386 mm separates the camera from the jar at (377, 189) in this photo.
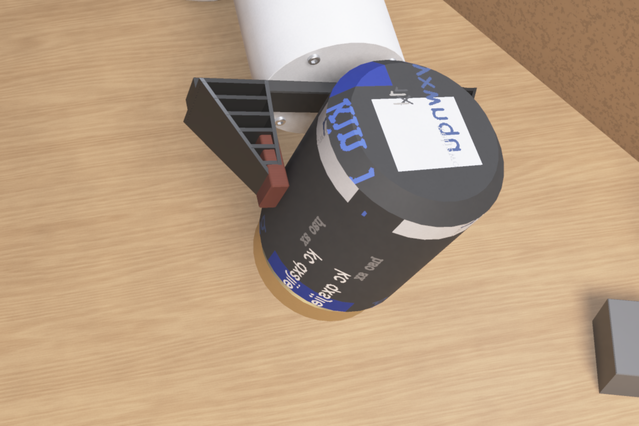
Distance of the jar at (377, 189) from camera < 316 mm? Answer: no
